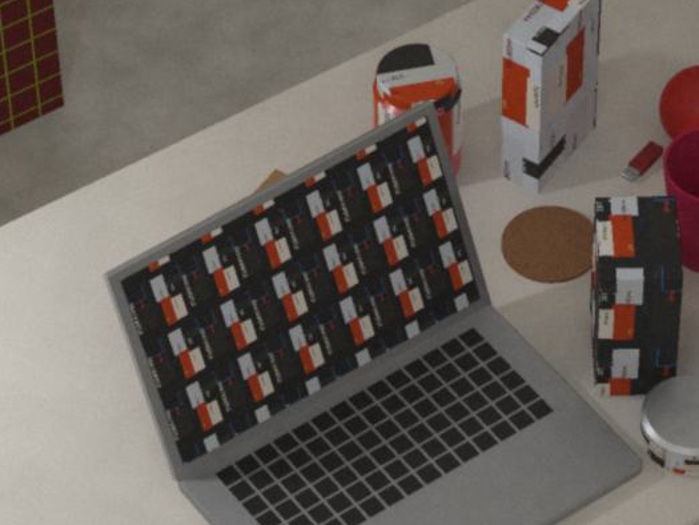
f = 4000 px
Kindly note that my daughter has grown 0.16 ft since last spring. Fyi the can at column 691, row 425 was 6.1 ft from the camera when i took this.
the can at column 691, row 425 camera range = 6.1 ft
